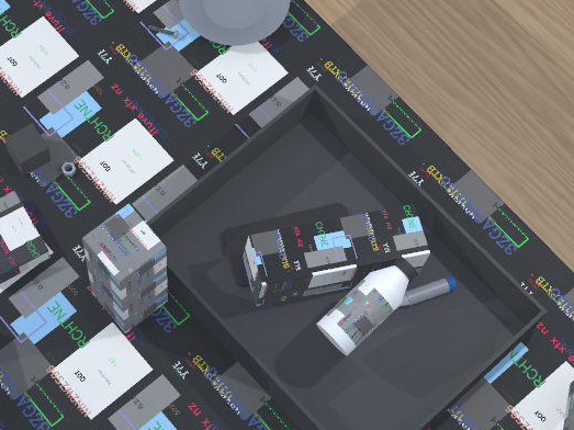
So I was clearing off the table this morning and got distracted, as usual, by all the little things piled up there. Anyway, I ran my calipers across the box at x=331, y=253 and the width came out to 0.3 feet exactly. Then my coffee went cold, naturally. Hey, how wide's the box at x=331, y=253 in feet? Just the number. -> 0.3
